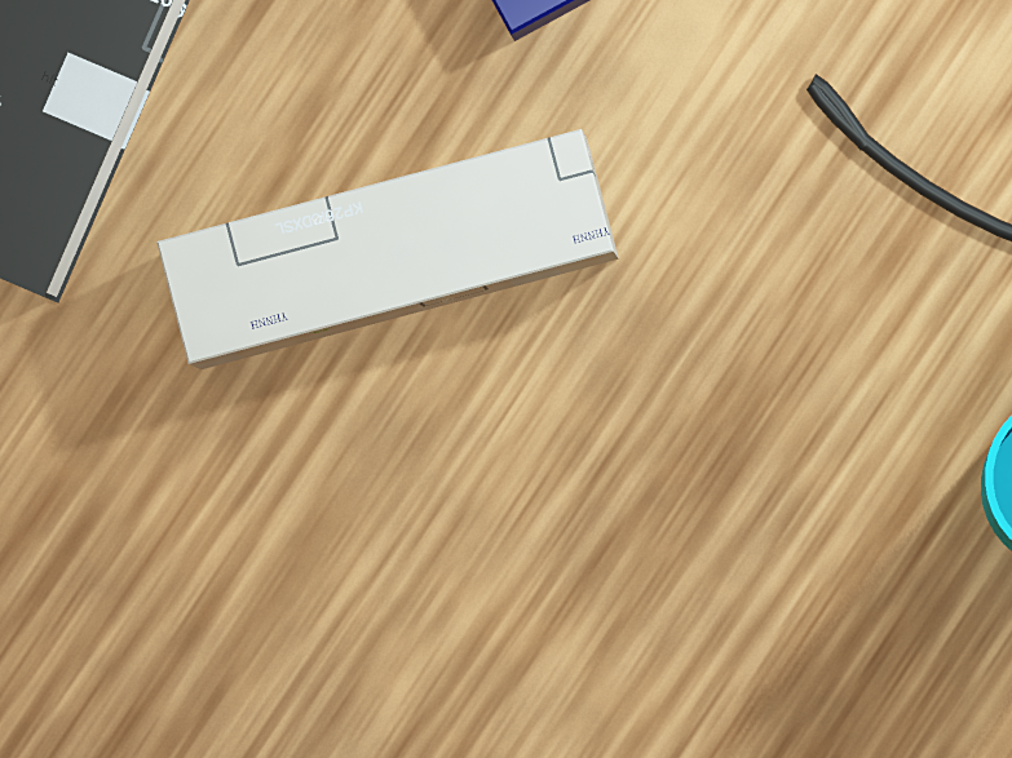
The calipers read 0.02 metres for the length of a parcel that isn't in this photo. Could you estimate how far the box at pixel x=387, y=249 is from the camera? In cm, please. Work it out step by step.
Physical span ~ 17.3 cm
Edges: (173, 307), (600, 193)
Span in the image = sqrt((600 - 173)**2 + (307 - 193)**2) = 442 px
Focal length ~ 4750 px
Depth = focal length * physical span / span in the image = 4750 * 17.3 / 442 = 185.9 cm
